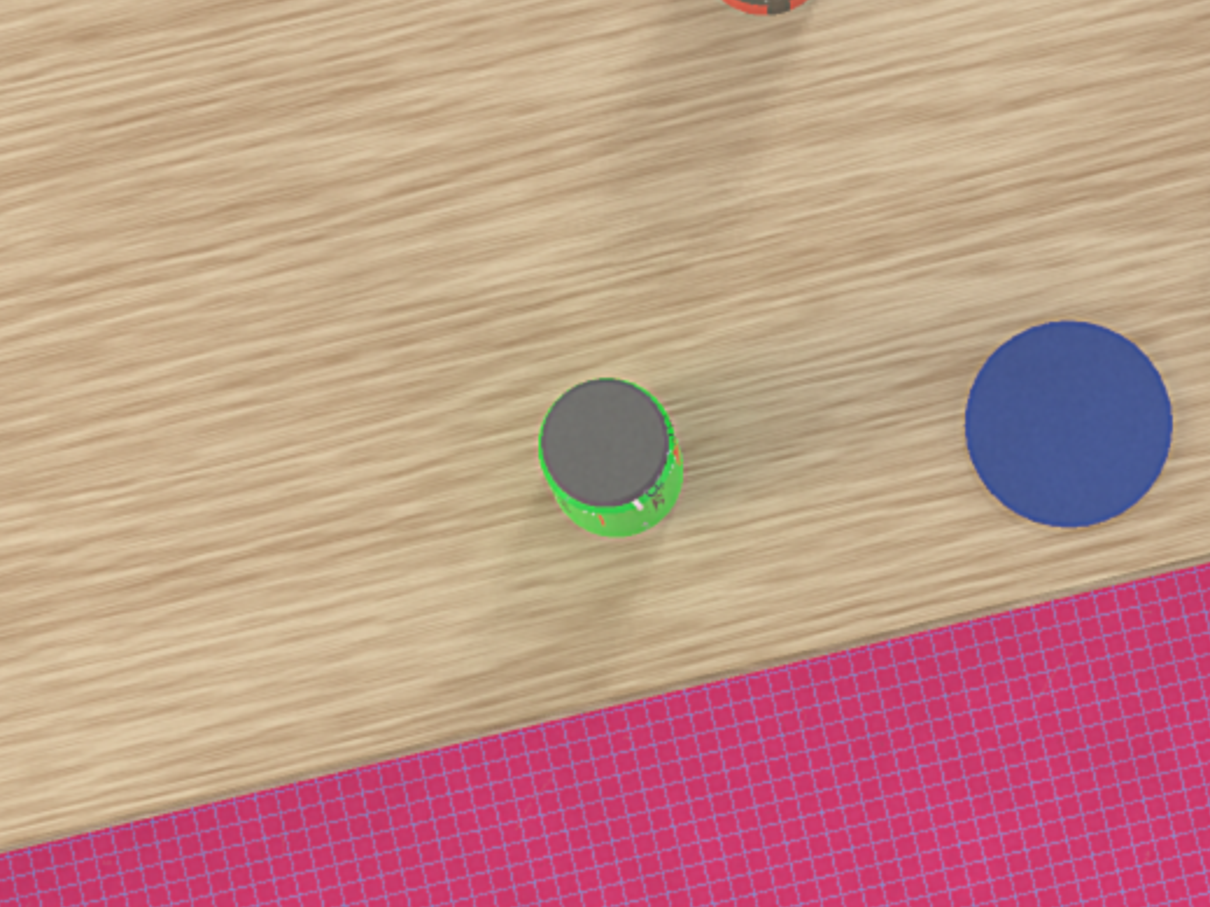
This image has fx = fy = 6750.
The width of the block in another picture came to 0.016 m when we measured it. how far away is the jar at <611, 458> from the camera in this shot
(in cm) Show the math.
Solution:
Physical size ≈ 6.4 cm
Edge pixels: (551, 488), (672, 427)
Size in the image = sqrt((672 - 551)^2 + (488 - 427)^2) = 136 px
Depth = focal length * physical size / size in the image = 6750 * 6.4 / 136 = 317.6 cm
